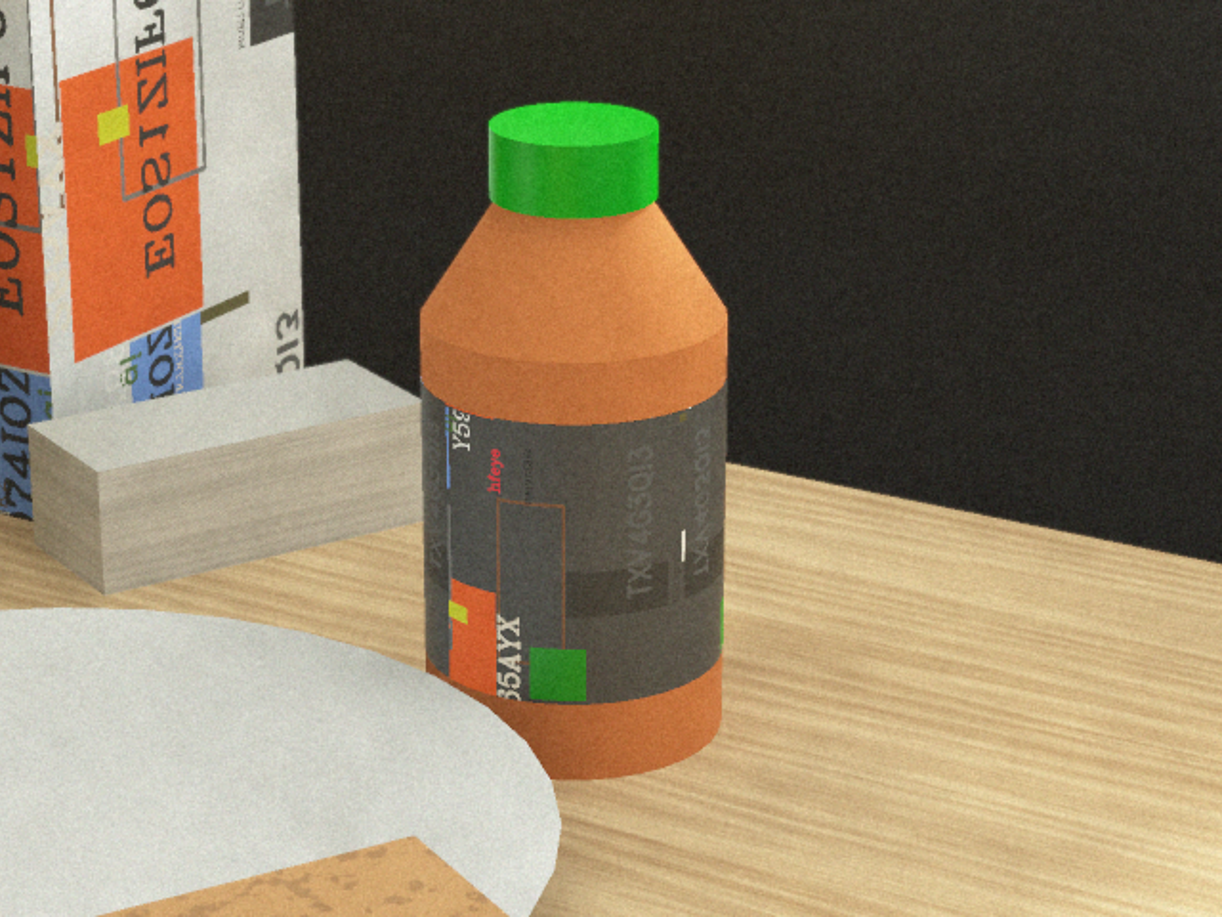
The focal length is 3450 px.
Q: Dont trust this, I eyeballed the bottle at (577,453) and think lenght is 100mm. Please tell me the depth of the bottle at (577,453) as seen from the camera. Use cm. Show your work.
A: True size ≈ 12.1 cm
Opposite edges: (573, 104), (573, 778)
Apparent size = 778 - 104 = 674 px
Depth = focal length × true size / apparent size = 3450 × 12.1 / 674 = 61.9 cm
